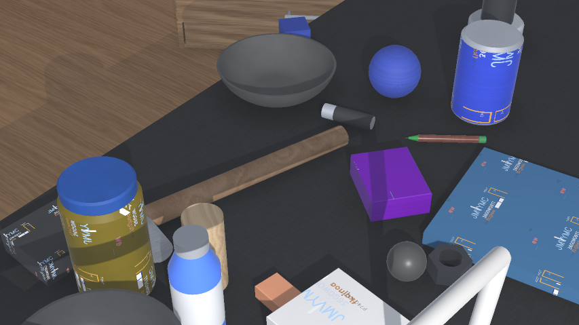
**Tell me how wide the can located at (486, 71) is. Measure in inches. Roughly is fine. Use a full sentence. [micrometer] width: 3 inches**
The physical width of the can located at (486, 71) comes out to 3 inches.

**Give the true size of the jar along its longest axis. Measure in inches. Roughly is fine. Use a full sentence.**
The longest visible dimension of the jar is 5 inches.

